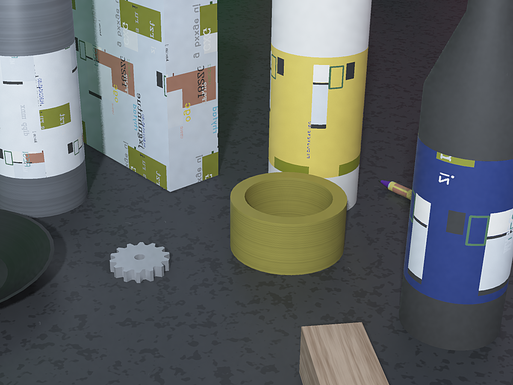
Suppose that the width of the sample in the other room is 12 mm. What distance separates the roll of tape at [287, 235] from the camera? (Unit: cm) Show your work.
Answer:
Real size ≈ 9.7 cm
Edge pixels: (230, 223), (345, 223)
Size in pixels = 345 - 230 = 115 px
Focal length ≈ 840 px
Depth = focal length · real size / size in pixels = 840 · 9.7 / 115 = 70.9 cm
